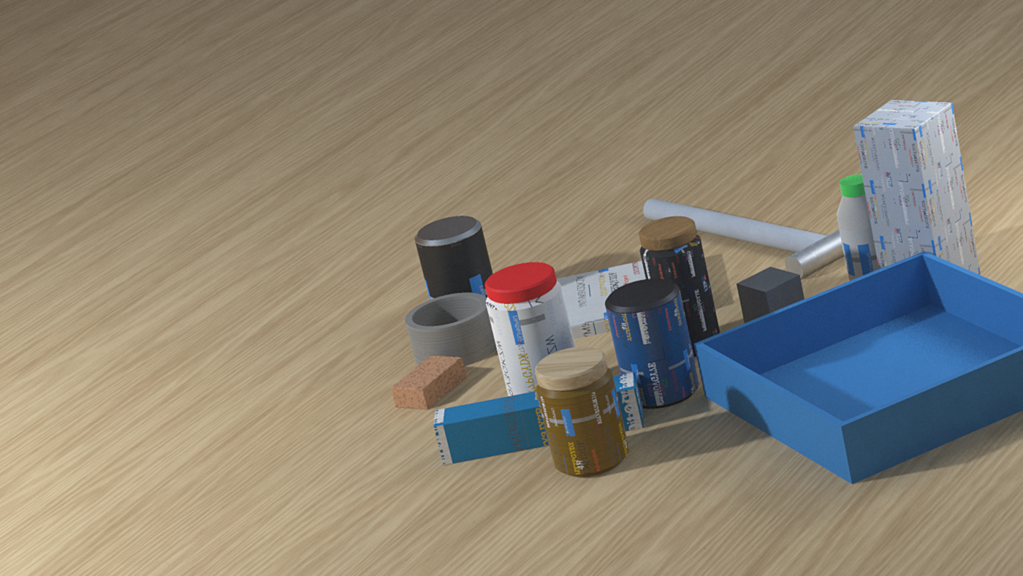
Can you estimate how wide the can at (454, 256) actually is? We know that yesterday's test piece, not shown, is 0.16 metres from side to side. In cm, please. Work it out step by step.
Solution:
Distance ≈ 285.5 cm
Endpoints: (421, 268), (487, 252)
Span in the image = √((487 - 421)² + (268 - 252)²) = 68 px
Focal length ≈ 2650 px
Actual span = distance × span in the image / focal length = 285.5 × 68 / 2650 = 7.3 cm
